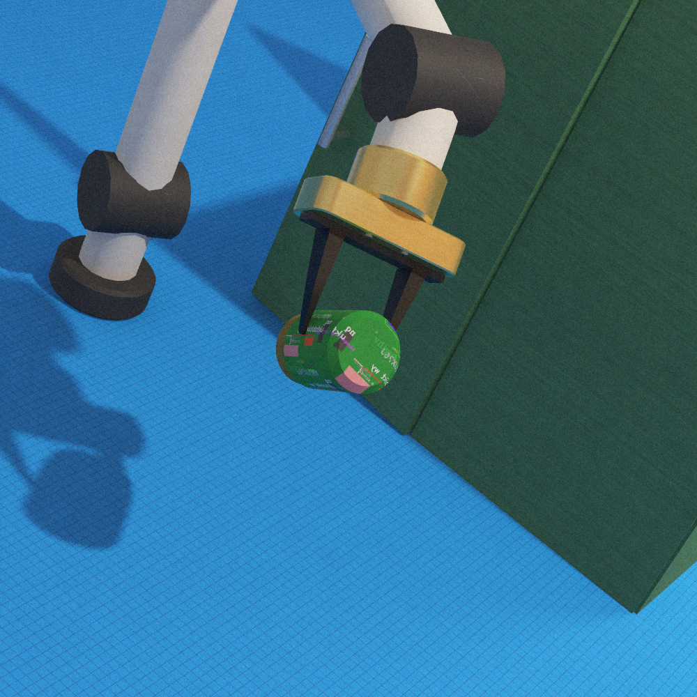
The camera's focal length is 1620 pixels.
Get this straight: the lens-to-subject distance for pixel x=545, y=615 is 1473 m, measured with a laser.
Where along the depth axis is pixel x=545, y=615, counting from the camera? 1473 m can't be right. It looks like about 1473 millimeters.
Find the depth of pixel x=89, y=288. 1553 millimeters
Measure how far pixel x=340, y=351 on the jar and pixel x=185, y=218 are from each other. 417 millimeters
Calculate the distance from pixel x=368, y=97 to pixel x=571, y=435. 421 millimeters
